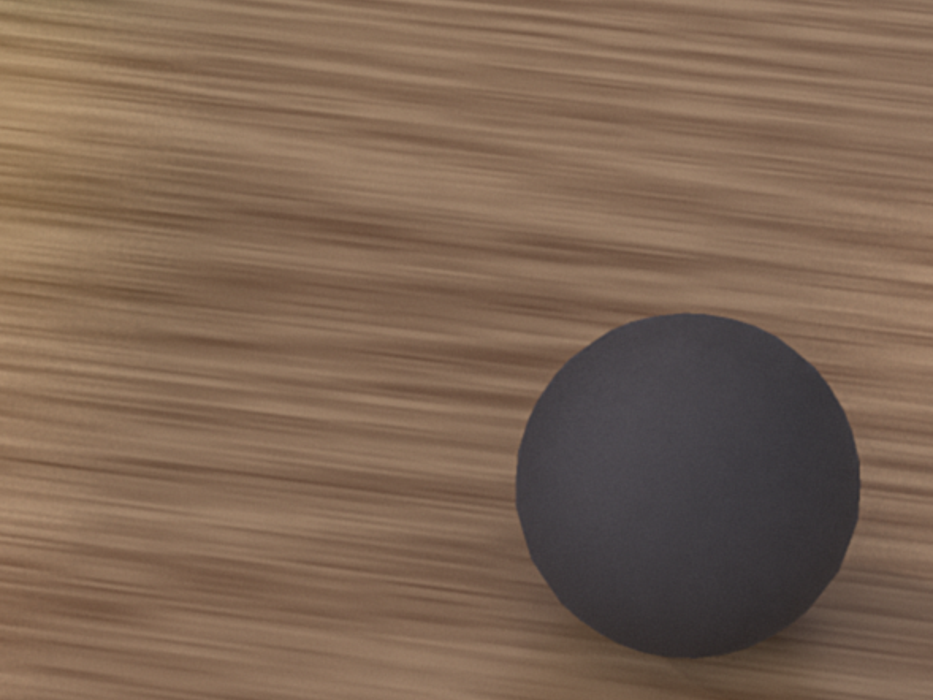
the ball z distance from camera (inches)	29.9
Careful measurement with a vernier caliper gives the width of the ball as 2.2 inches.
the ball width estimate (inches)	2.2
